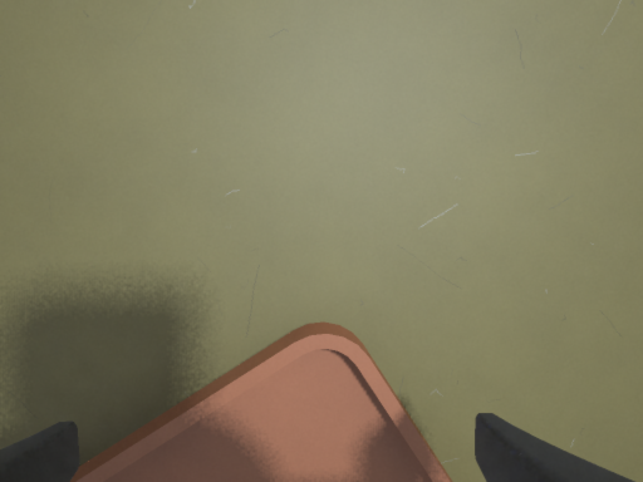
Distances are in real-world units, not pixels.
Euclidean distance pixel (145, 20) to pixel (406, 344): 141mm
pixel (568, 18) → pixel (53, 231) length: 188mm
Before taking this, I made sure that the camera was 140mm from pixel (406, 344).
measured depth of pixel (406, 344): 140mm
